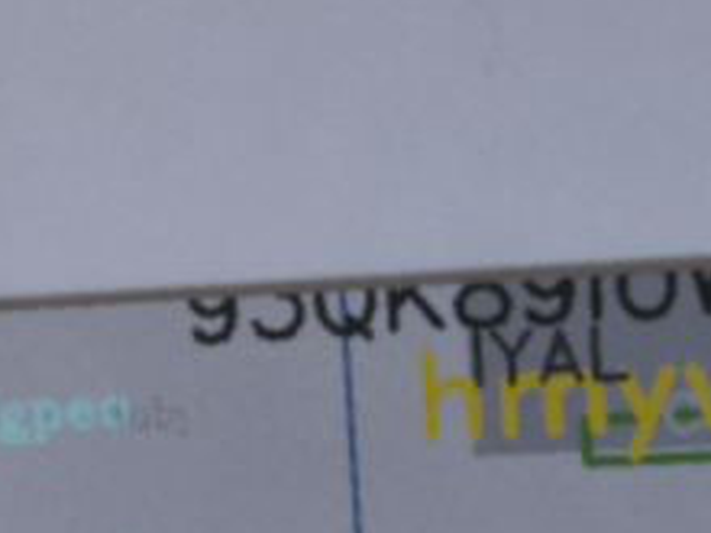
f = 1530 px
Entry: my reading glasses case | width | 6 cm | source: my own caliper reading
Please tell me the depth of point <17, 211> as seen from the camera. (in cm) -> 15.2 cm
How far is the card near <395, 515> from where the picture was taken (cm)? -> 15 cm
